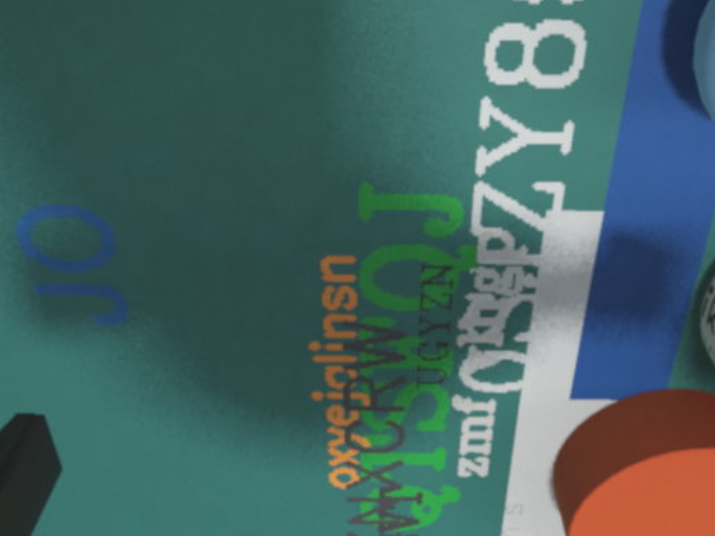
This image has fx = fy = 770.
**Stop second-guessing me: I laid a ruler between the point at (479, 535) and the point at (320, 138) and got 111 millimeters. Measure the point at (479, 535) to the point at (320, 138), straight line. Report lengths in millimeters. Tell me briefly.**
Straight line: 111 millimeters.

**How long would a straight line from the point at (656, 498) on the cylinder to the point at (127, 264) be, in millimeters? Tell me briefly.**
It comes to 117 millimeters.

